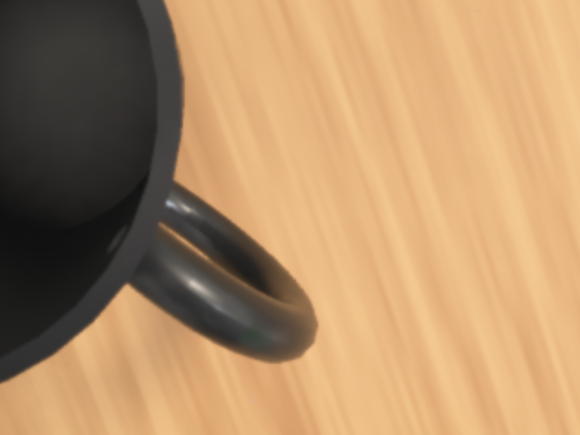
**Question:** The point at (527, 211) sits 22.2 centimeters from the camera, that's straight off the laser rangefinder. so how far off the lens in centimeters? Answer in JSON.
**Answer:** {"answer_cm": 22.2}

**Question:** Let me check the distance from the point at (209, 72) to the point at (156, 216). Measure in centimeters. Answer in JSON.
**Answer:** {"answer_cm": 11.1}

